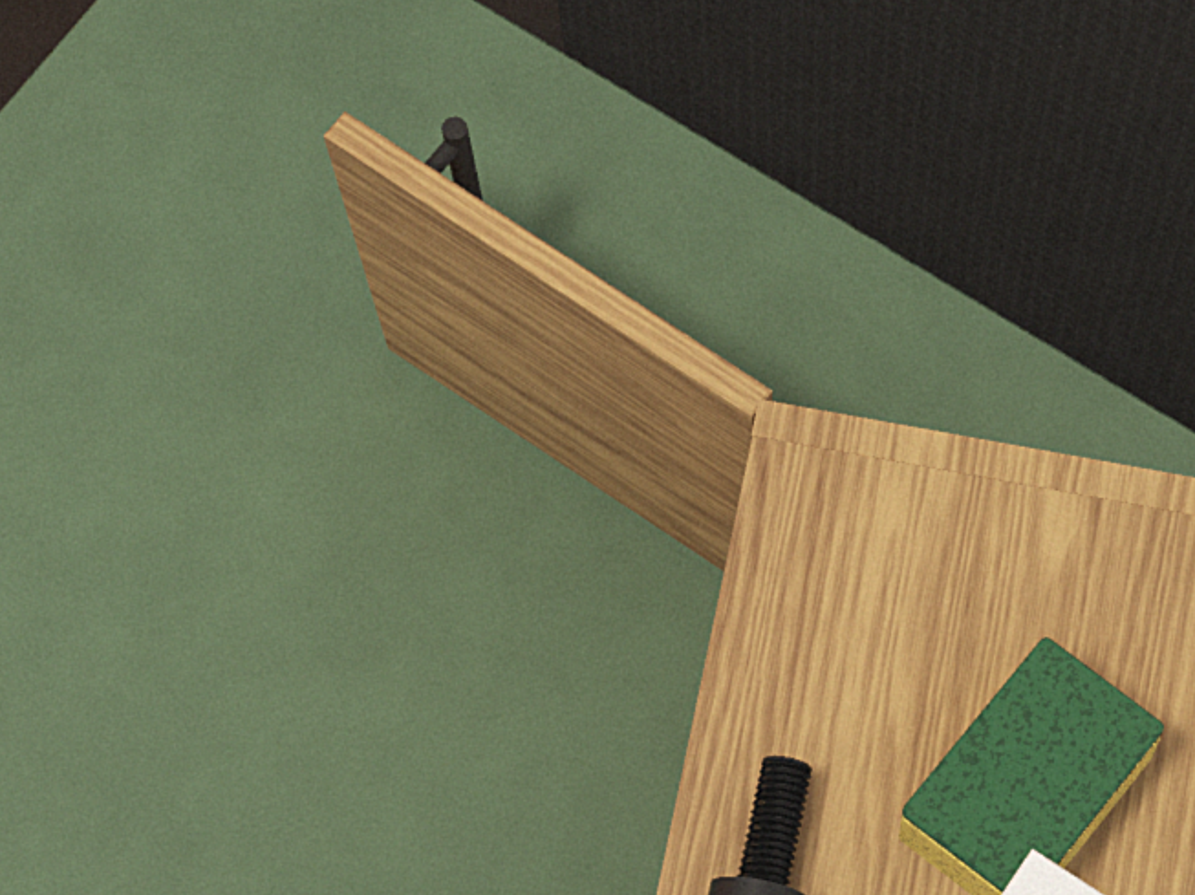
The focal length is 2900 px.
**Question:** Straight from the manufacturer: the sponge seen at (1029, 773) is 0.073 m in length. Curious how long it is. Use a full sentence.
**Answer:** Along its longest axis, the sponge seen at (1029, 773) measures 0.073 m.

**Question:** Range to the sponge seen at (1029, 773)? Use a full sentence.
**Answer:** The range from the camera to the sponge seen at (1029, 773) is 0.829 m.

